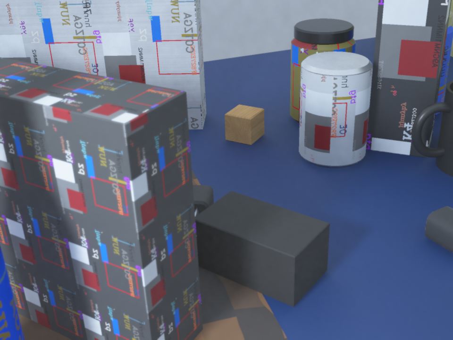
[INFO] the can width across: 7.1 cm
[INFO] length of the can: 12.6 cm
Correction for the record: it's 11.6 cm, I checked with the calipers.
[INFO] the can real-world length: 11.6 cm
